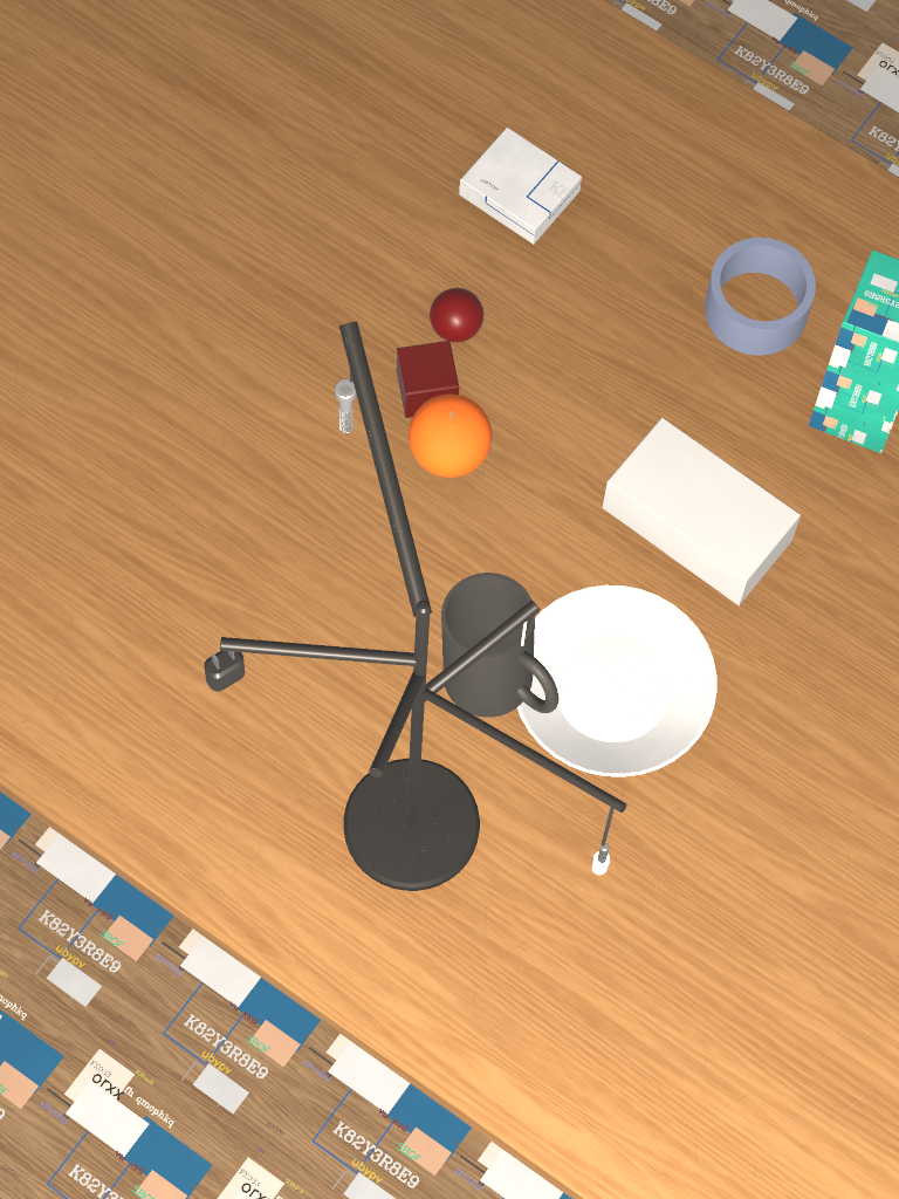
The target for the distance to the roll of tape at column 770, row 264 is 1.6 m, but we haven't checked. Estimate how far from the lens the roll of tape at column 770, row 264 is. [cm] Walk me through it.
Real span ≈ 9.0 cm
Opposite edges: (710, 284), (810, 309)
Span in the image = √((810 - 710)² + (309 - 284)²) = 103 px
Focal length ≈ 2780 px
Depth = focal length × real span / span in the image = 2780 × 9.0 / 103 = 242.9 cm
